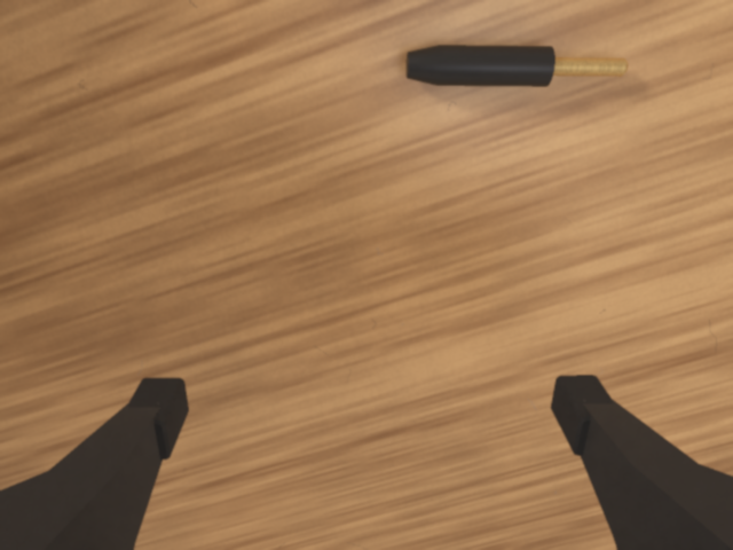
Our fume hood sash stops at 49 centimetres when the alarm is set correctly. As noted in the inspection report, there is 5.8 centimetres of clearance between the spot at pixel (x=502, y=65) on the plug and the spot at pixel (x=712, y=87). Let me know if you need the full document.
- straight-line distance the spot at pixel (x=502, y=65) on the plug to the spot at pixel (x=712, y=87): 5.8 centimetres
